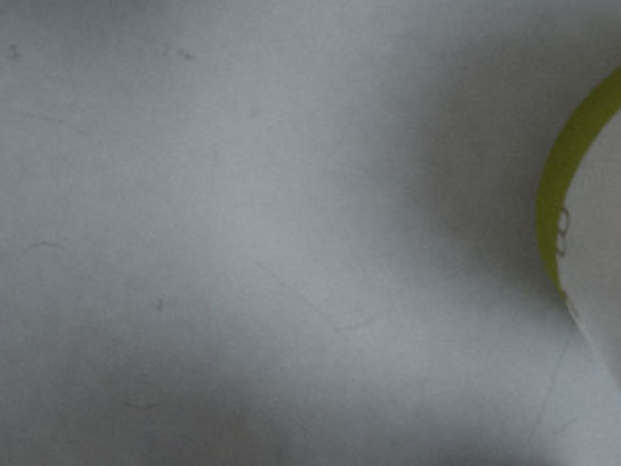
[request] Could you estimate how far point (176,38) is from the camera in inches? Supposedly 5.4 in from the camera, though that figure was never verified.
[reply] 4.1 in
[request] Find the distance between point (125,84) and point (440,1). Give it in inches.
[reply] 2.2 in
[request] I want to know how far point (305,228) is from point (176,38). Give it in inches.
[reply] 1.6 in
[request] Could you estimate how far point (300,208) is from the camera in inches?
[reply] 4.4 in
